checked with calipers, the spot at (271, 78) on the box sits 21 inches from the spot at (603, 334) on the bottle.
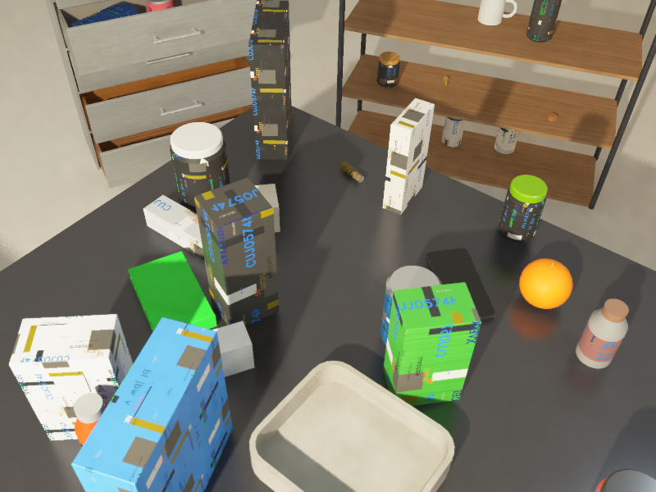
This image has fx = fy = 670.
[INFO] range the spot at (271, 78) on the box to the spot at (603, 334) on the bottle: 21 inches
